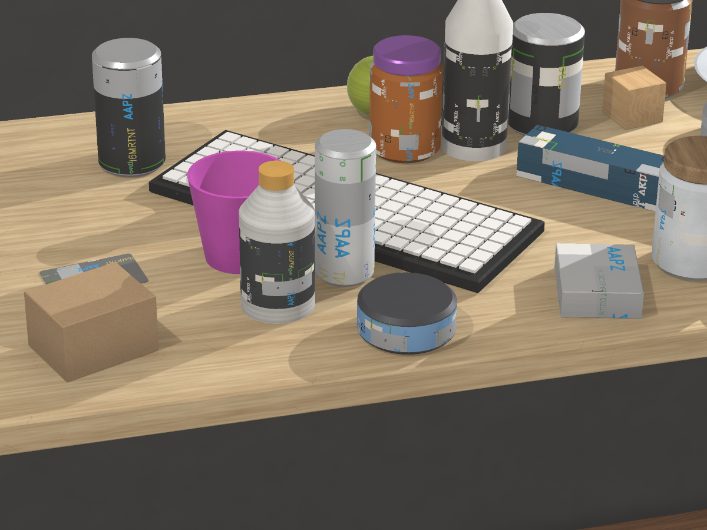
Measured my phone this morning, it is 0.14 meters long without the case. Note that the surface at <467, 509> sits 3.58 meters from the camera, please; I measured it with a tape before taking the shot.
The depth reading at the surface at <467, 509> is 3.58 meters.
